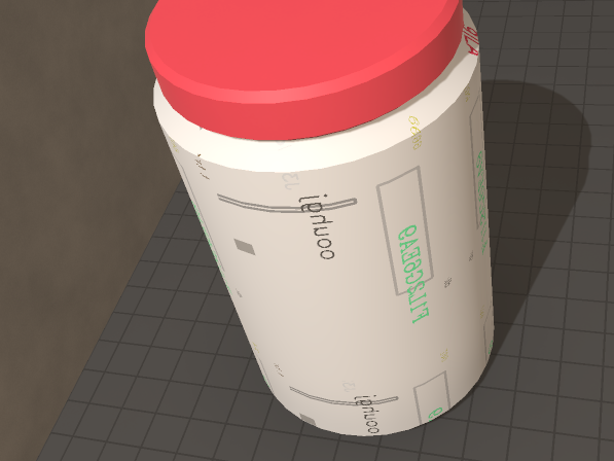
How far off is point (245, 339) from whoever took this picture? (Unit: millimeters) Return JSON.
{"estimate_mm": 336}
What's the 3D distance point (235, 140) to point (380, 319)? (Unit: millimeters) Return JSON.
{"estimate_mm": 72}
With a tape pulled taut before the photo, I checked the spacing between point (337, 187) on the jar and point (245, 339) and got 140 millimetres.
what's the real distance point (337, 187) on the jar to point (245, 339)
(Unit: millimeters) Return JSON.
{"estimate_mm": 140}
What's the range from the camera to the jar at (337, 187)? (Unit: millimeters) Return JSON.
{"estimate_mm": 197}
